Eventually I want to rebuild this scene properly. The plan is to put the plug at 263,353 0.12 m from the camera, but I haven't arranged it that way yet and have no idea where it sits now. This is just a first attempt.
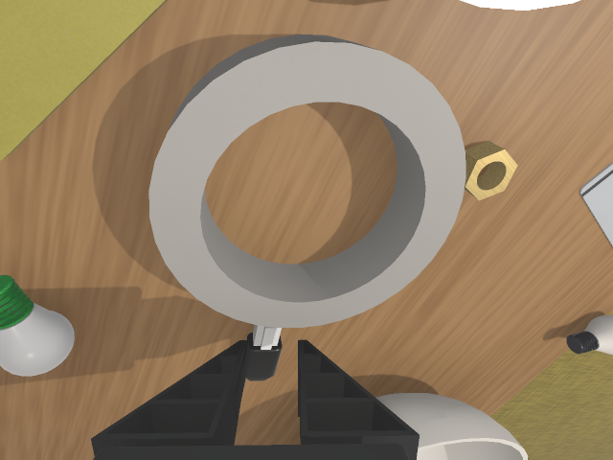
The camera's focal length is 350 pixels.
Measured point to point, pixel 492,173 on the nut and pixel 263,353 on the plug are 0.13 m apart.
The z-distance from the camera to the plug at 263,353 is 0.17 m.
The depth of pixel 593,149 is 0.15 m.
